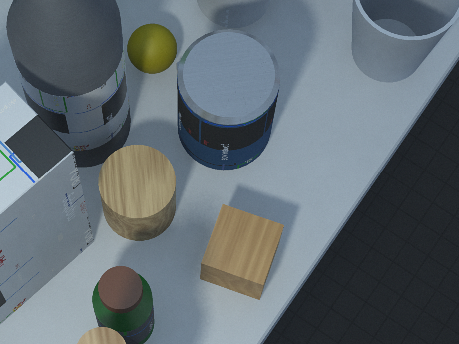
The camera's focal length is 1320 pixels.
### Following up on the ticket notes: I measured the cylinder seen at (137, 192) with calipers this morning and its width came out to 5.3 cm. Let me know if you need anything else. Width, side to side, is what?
5.3 cm

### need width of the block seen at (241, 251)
4.6 cm

